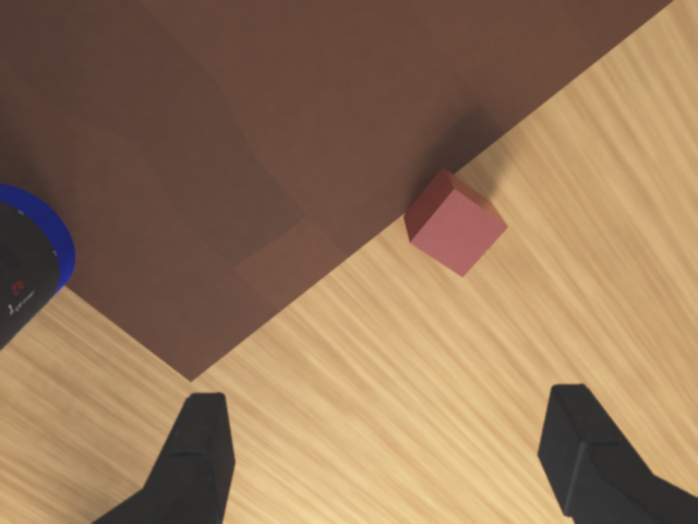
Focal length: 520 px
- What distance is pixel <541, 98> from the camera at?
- 21 centimetres
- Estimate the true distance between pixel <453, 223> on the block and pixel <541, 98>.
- 6.2 centimetres
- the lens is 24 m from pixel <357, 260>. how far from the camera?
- Roughly 24.3 centimetres. The 24 m figure must have the wrong number or unit.
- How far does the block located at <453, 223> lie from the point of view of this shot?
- 20.5 centimetres
